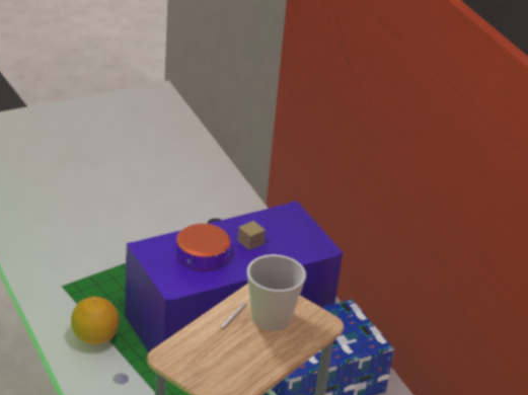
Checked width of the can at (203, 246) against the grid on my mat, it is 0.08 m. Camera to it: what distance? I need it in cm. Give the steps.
Physical size ≈ 8.0 cm, as given
Edges: (176, 247), (229, 247)
Apparent size = 229 − 176 = 53 px
Focal length ≈ 1350 px
Distance = focal length × physical size ÷ apparent size = 1350 × 8.0 ÷ 53 = 203.8 cm
